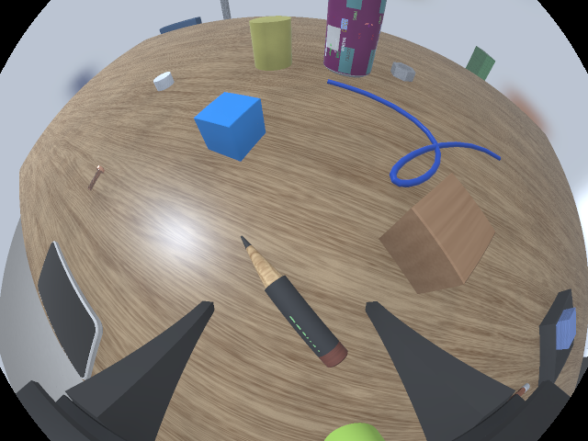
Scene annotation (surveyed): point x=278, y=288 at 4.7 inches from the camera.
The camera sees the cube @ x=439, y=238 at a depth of 3.6 inches.
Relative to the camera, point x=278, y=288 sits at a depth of 4.7 inches.
